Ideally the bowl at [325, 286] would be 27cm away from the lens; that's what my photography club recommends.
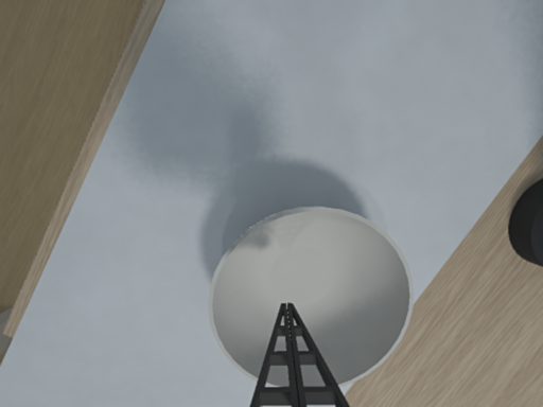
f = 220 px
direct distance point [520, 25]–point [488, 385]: 34.8cm
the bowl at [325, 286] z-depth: 20.9cm
